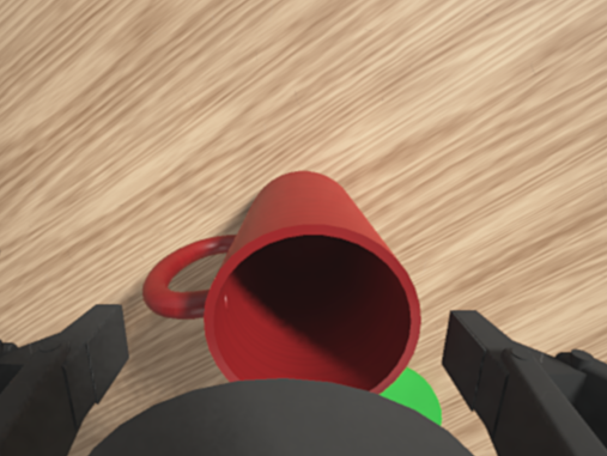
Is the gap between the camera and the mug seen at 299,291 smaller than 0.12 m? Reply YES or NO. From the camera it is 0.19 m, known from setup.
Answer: NO
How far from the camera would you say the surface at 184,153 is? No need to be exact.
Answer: About 0.2 m
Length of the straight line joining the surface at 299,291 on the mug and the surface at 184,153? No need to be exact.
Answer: About 0.1 m
